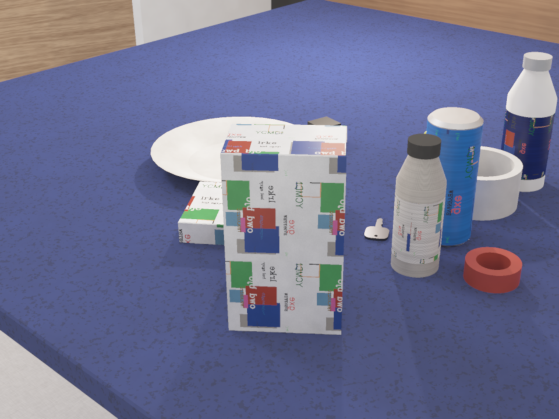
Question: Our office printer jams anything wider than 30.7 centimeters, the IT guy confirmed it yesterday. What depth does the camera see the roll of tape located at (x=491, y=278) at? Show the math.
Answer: Real span ≈ 5.0 cm
Opposite edges: (464, 266), (520, 274)
Span in pixels = √((520 − 464)² + (274 − 266)²) = 57 px
Focal length ≈ 790 px
Depth = focal length × real span ÷ span in pixels = 790 × 5.0 ÷ 57 = 69.3 cm
